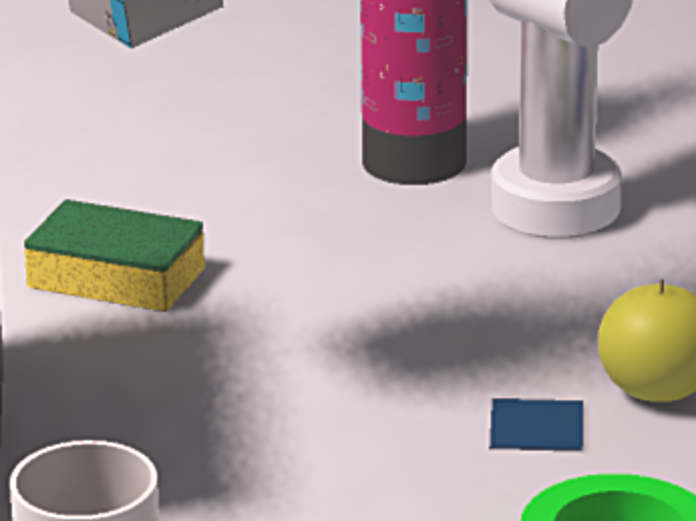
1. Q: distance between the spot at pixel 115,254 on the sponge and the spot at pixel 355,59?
0.42 m
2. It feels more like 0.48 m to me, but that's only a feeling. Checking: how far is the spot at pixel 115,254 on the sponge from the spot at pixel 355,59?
0.42 m
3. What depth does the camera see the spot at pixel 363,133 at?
2.27 m
